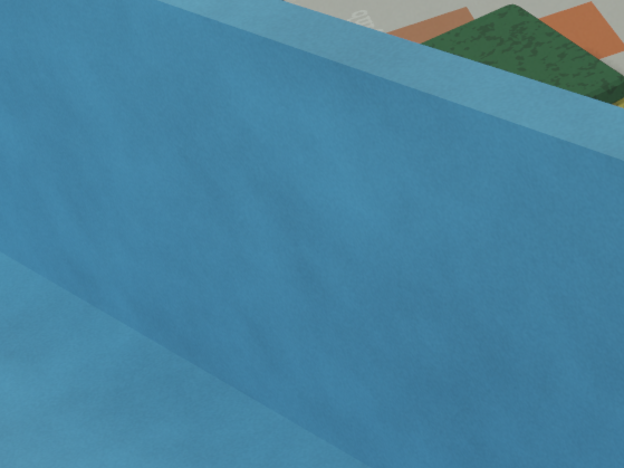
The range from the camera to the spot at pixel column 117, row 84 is 458 millimetres.
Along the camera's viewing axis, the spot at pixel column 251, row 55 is 398 millimetres out.
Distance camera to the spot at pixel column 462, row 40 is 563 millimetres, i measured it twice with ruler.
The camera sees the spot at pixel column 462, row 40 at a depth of 563 millimetres.
